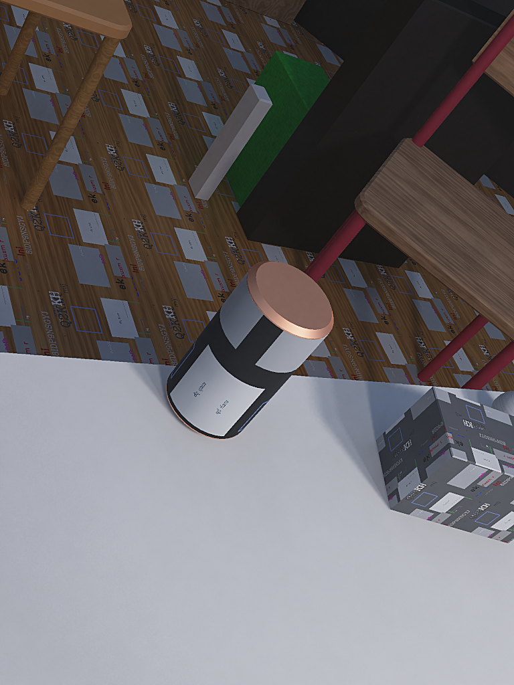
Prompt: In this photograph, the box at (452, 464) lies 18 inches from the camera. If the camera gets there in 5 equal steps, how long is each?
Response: 3.6 inches

